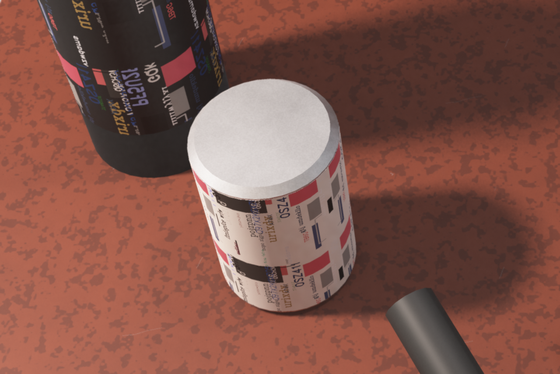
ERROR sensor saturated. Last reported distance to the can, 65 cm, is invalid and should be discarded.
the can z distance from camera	59 cm
